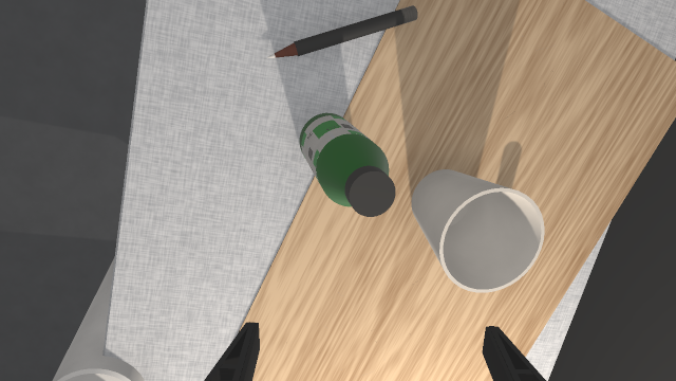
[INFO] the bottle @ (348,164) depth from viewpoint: 0.331m
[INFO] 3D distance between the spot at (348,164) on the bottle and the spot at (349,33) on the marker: 0.148m
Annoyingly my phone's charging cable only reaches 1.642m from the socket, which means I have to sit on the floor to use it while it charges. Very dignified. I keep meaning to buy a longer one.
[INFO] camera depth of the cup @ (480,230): 0.482m
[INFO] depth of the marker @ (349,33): 0.423m
